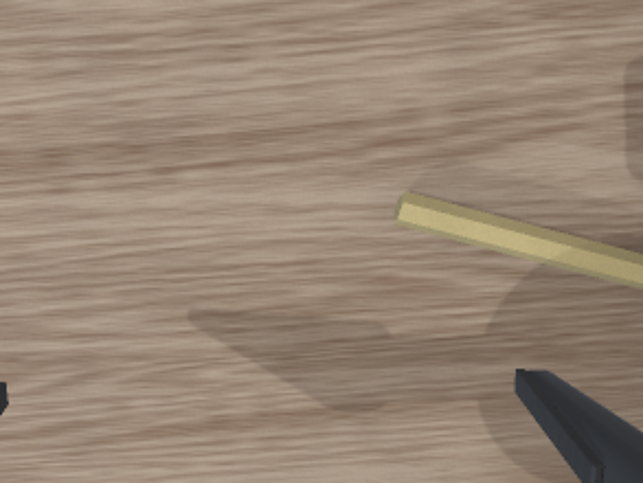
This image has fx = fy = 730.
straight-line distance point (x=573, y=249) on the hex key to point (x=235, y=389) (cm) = 9.2
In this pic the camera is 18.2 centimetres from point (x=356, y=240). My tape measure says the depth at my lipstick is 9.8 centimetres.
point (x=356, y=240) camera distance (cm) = 18.2
